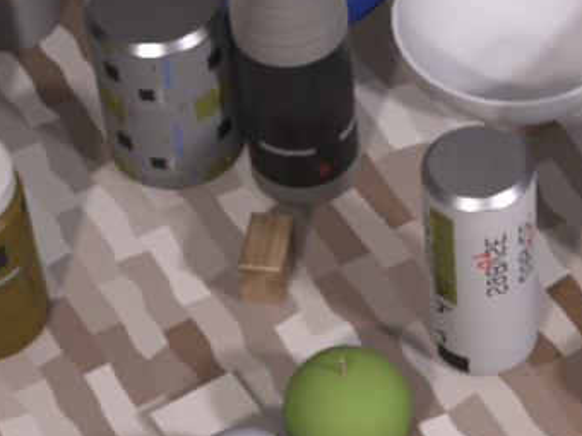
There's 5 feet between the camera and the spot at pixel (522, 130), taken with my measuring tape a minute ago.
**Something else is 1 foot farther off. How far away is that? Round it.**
6 feet

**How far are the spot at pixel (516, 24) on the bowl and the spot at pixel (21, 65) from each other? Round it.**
approximately 1 foot

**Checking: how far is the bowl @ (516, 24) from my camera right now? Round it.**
approximately 5 feet

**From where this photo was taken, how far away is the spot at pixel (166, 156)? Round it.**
approximately 5 feet

